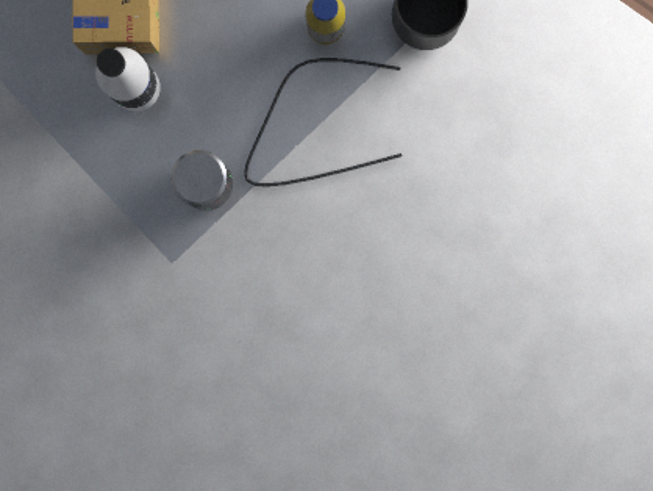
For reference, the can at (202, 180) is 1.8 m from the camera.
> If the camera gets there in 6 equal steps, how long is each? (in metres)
0.3
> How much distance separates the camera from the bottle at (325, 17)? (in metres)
1.79
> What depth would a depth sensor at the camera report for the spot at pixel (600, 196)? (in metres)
1.92
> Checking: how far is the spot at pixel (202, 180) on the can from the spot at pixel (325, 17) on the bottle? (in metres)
0.23
